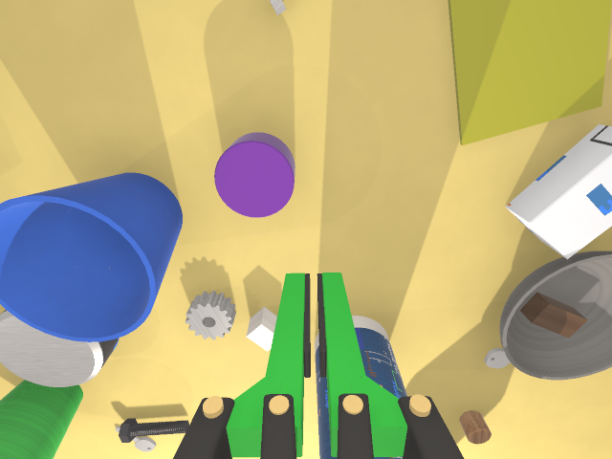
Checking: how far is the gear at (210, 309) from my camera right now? roughly 26.2 centimeters
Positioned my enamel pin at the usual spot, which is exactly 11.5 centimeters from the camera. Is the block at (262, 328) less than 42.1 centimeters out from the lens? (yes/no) yes
